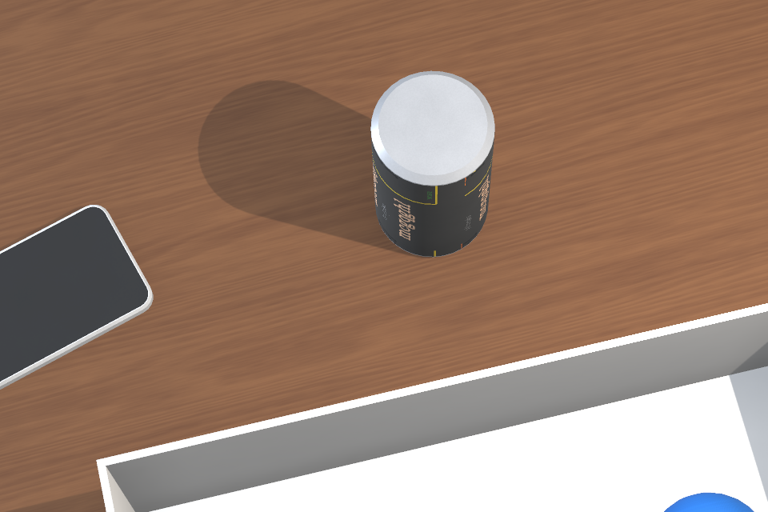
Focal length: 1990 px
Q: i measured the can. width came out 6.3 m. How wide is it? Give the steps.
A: 6.3 m can't be right, so I'll go by the picture.
Depth ≈ 106.7 cm
Edge pixels: (373, 164), (491, 164)
Span in the image = 491 − 373 = 118 px
Actual span = depth × span in the image / focal length = 106.7 × 118 / 1990 = 6.3 cm
